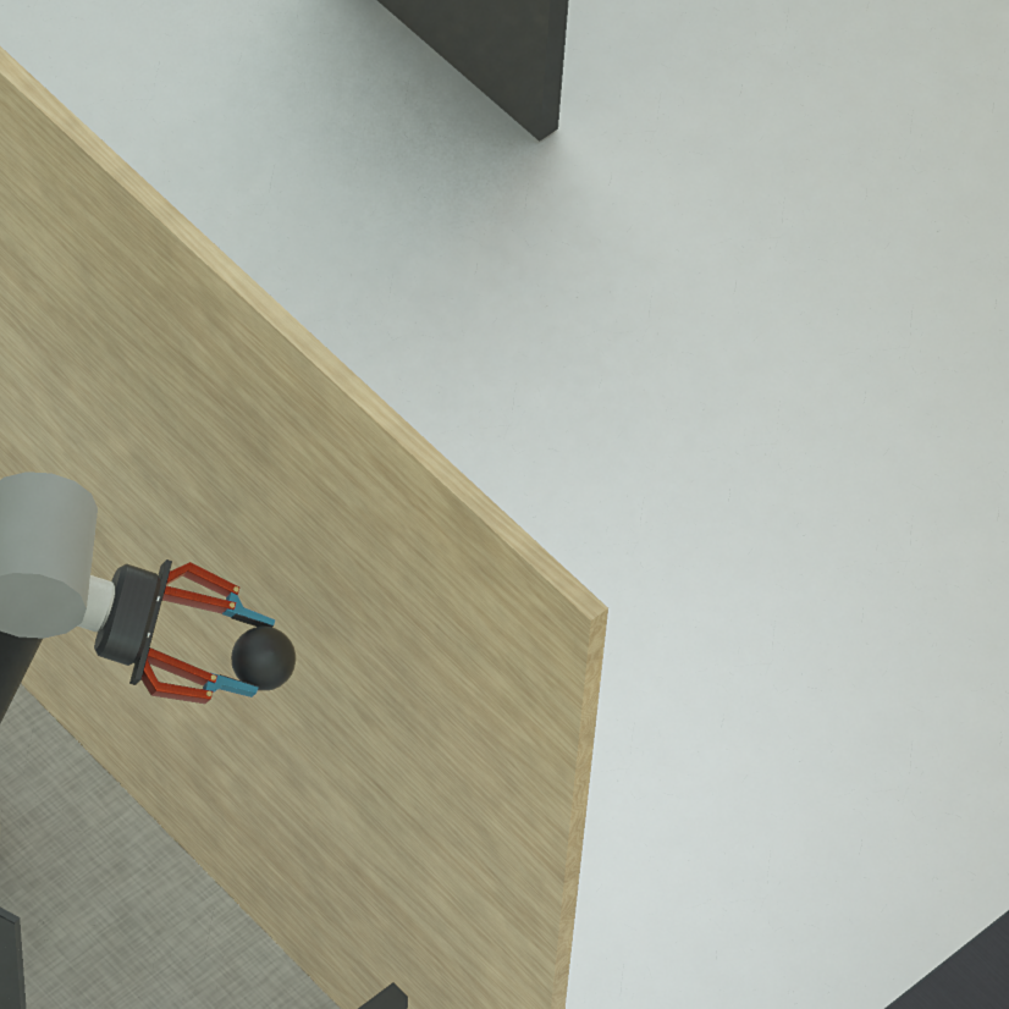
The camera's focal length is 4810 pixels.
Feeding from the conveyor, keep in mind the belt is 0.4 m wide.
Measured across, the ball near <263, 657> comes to 0.06 m.
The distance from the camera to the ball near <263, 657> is 4.16 m.
